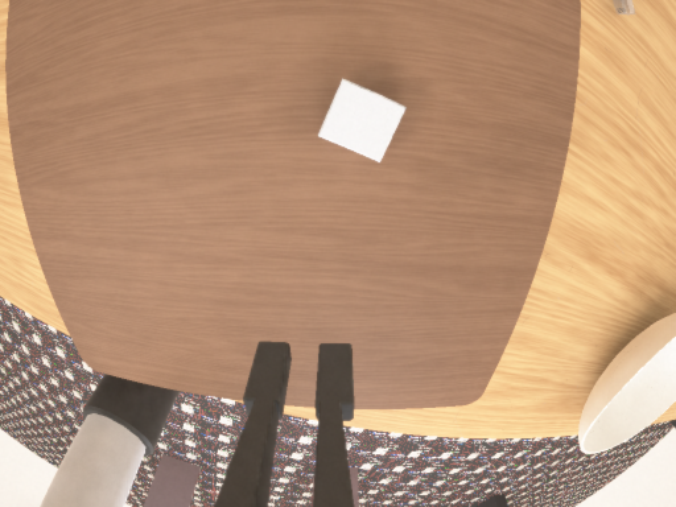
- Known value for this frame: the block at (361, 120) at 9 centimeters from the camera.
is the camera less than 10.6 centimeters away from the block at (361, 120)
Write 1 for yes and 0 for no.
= 1
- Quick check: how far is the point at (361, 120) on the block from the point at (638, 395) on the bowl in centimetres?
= 31.4
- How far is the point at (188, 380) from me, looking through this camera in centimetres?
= 16.6
